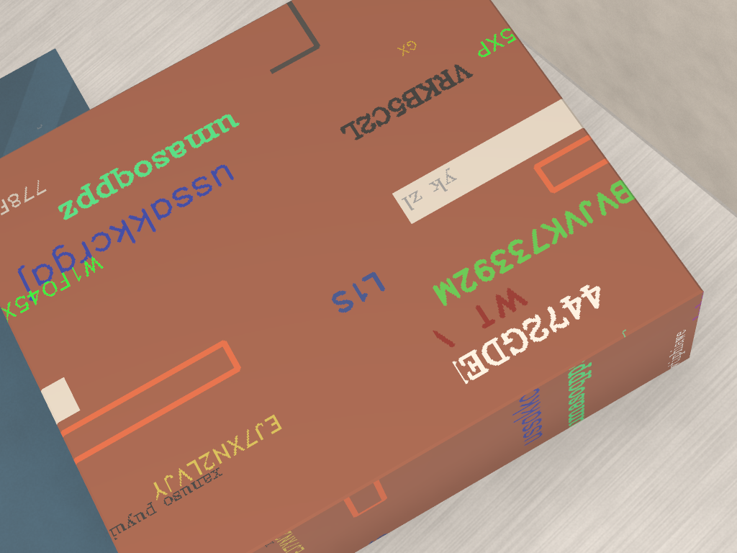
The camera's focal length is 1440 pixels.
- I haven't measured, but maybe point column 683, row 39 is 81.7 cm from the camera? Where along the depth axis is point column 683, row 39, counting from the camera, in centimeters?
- Roughly 73.1 cm.
